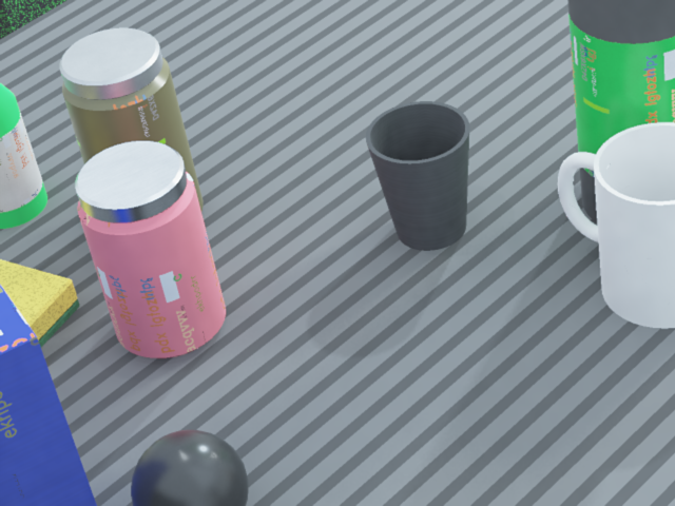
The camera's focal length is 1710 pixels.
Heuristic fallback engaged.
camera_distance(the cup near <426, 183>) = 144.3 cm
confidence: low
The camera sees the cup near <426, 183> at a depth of 112.4 cm.
